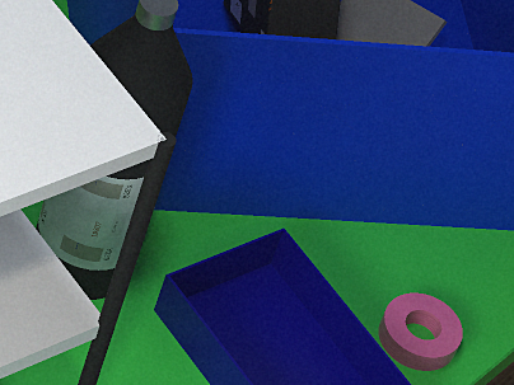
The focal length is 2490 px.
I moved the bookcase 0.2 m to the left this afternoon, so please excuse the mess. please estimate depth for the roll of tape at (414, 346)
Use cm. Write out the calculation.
Real span ≈ 6.6 cm
Endpoints: (385, 314), (455, 349)
Apparent span = √((455 − 385)² + (349 − 314)²) = 78 px
Distance = focal length × real span ÷ apparent span = 2490 × 6.6 ÷ 78 = 210.7 cm
